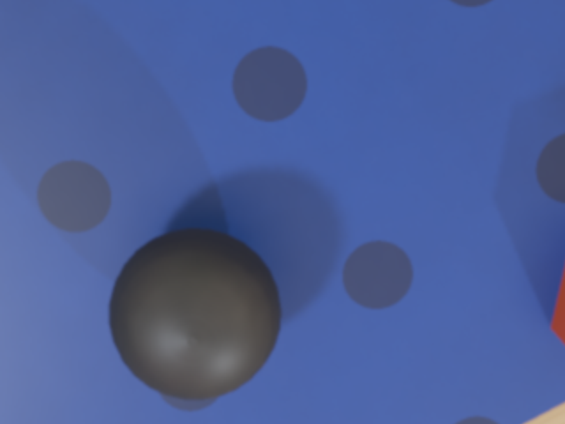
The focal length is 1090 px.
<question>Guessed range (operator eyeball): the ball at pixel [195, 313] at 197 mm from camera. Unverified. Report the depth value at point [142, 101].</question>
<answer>261 mm</answer>
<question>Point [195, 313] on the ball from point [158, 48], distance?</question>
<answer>66 mm</answer>
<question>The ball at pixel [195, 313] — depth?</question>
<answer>232 mm</answer>
